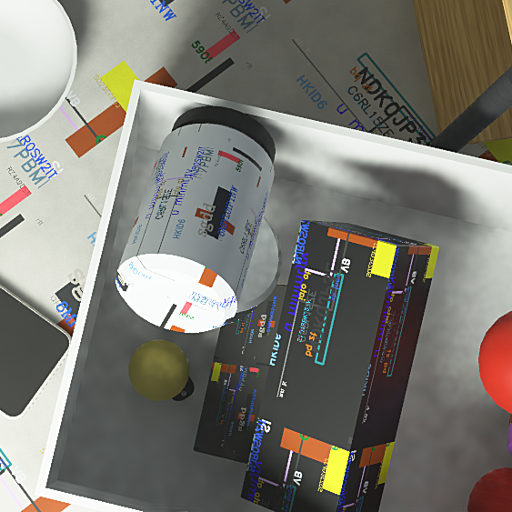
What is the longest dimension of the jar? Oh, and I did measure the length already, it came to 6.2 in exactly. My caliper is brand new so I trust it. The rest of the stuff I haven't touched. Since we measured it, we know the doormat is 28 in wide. 6.2 in
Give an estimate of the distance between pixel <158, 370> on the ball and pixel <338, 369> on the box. 6.6 in
